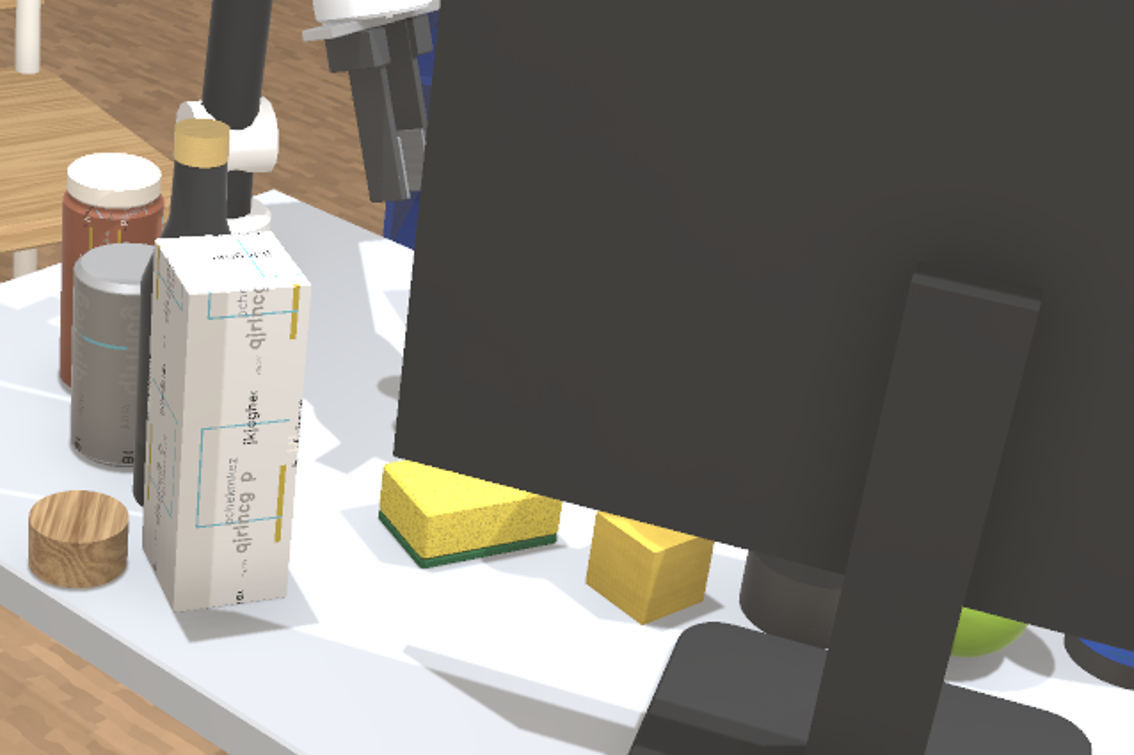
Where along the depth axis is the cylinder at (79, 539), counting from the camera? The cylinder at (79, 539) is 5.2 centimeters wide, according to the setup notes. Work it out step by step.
Physical span ≈ 5.2 cm (as stated)
Endpoints: (29, 539), (127, 539)
Span in the image = 127 − 29 = 98 px
Focal length ≈ 2040 px
Depth = focal length × physical span / span in the image = 2040 × 5.2 / 98 = 108.2 cm
